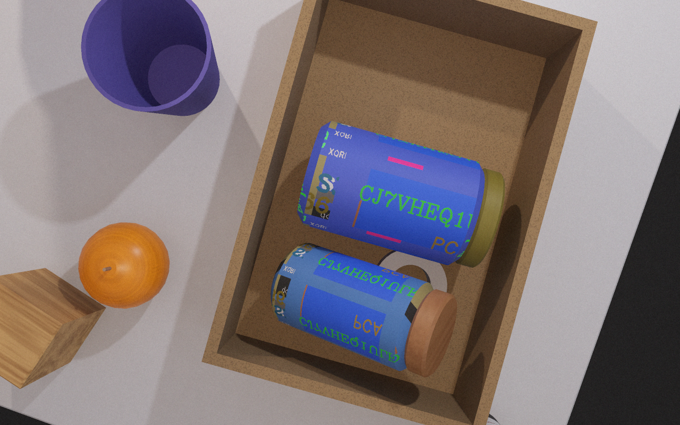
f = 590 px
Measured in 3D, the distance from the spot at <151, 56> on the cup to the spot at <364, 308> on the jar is 10 inches.
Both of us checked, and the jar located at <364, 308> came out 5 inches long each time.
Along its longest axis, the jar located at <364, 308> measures 5 inches.
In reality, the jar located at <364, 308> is 2 inches wide.
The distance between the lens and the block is 15 inches.
